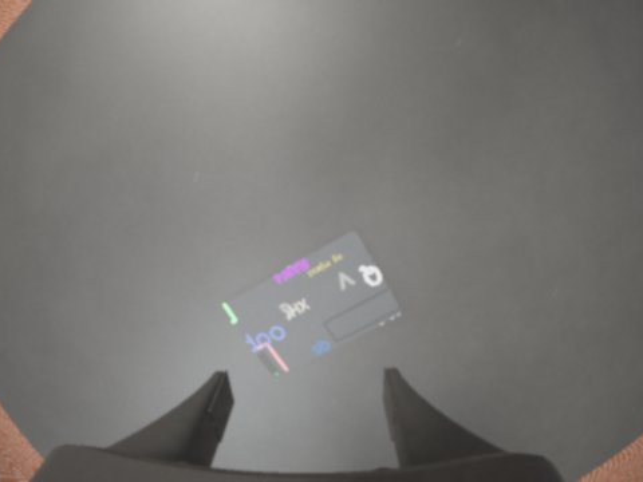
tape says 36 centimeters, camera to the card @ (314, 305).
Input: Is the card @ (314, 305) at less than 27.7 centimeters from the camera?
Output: No
